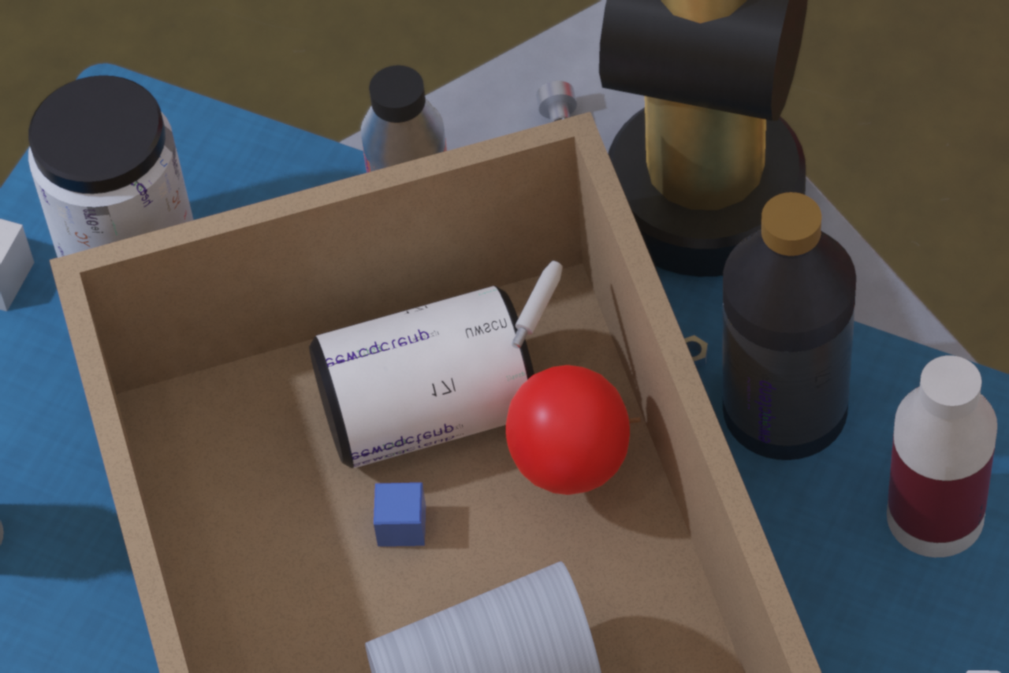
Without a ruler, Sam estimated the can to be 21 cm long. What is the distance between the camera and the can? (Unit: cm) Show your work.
Physical span ≈ 11.2 cm
Edges: (322, 405), (526, 347)
Span in pixels = √((526 - 322)² + (405 - 347)²) = 212 px
Focal length ≈ 3010 px
Distance = focal length × physical span / span in pixels = 3010 × 11.2 / 212 = 159.0 cm
